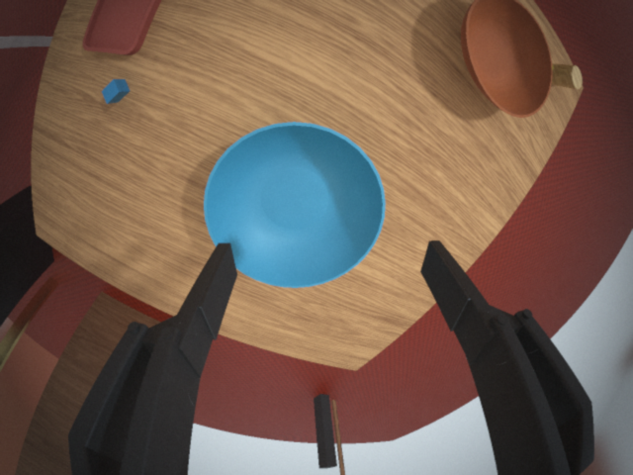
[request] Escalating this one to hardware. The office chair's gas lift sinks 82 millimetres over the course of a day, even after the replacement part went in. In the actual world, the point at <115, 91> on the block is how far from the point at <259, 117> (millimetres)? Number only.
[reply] 173
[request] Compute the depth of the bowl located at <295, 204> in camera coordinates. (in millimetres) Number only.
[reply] 279
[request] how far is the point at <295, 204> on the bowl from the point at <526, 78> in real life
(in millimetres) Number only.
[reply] 350
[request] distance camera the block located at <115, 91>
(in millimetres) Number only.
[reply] 169
